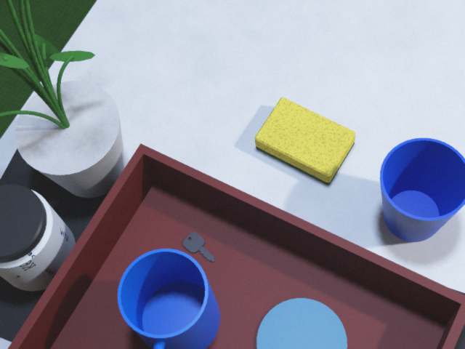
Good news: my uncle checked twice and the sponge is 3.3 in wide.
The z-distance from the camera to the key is 39.2 in.
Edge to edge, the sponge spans 3.3 in.
